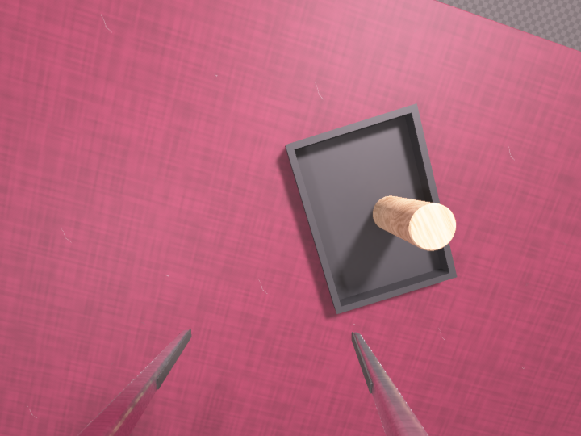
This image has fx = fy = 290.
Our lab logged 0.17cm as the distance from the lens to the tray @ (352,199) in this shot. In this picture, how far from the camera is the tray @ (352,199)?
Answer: About 30.7cm, going by the photo. Is 0.17cm a typo?
